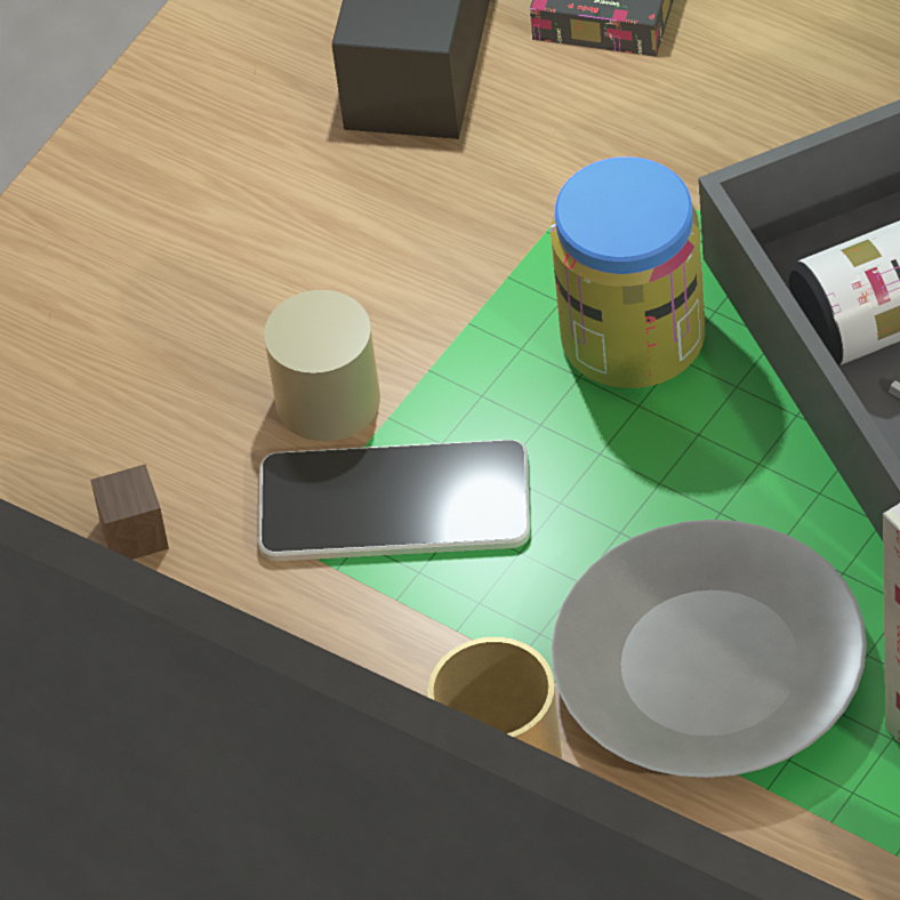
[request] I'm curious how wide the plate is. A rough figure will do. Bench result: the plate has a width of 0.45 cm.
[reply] 0.45 cm can't be right. It looks like about 18 cm.
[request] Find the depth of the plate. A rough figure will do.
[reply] about 275 cm
